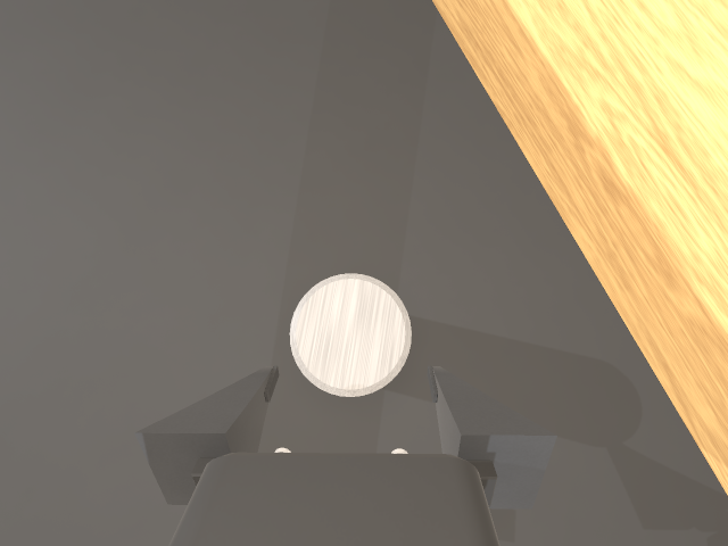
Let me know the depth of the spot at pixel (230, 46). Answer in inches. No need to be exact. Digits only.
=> 14
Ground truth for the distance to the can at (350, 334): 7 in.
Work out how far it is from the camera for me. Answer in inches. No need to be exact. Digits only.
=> 7
